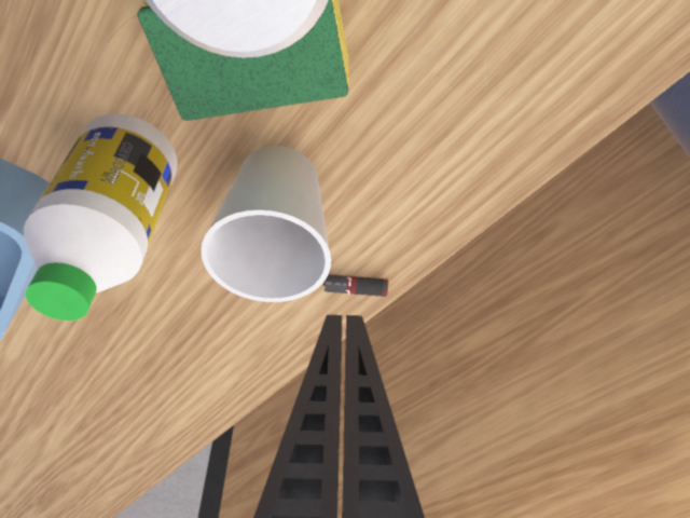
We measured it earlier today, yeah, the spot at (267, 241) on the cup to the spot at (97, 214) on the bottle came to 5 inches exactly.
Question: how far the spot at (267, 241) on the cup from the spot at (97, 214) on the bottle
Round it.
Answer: Straight line: 5 inches.

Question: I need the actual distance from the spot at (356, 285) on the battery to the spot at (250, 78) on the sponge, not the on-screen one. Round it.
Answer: It comes to 8 inches.

